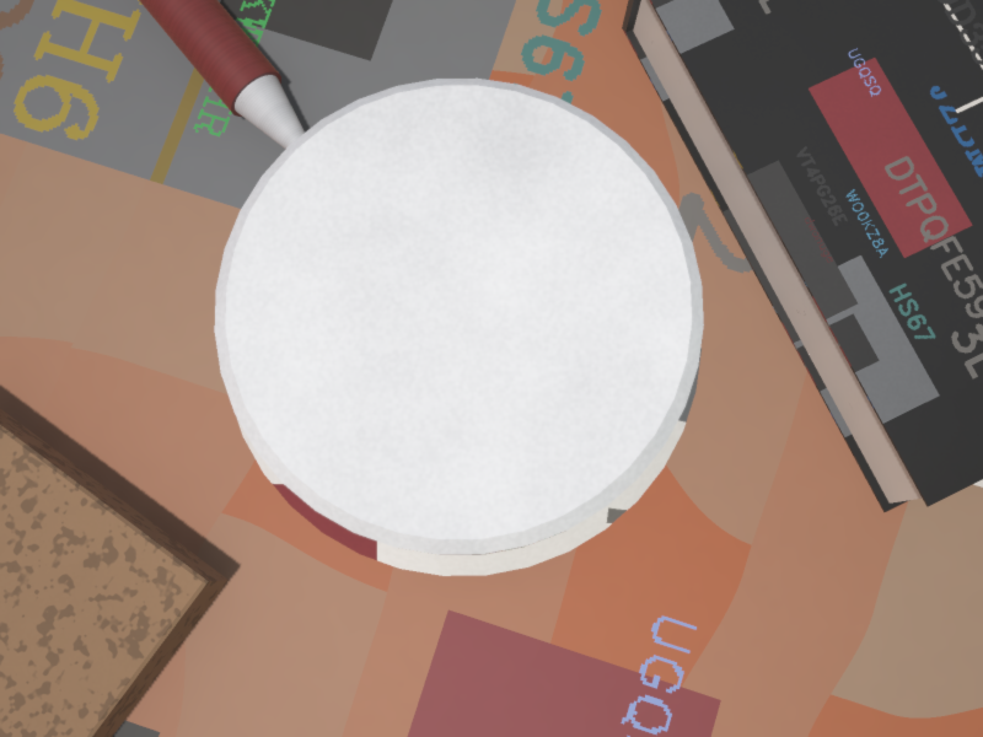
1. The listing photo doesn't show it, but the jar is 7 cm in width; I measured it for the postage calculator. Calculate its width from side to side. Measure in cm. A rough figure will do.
7 cm.
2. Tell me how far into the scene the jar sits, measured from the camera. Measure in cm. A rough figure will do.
About 16 cm.
